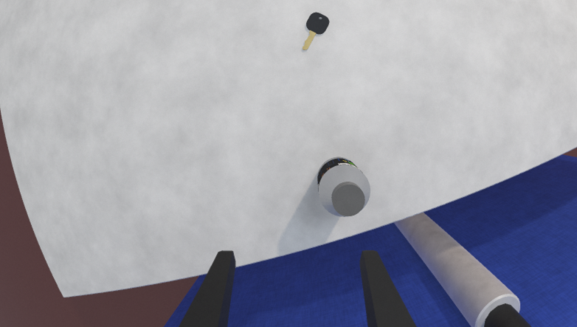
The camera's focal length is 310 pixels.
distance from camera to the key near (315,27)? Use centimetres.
Close to 36.3cm.
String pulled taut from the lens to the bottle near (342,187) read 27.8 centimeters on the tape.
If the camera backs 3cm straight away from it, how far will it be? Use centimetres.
It works out to 30.8cm.
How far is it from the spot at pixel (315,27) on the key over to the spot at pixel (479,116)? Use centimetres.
It comes to 24.8cm.
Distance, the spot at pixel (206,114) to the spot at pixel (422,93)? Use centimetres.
27.7cm
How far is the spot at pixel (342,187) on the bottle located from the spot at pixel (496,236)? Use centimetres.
It comes to 62.2cm.
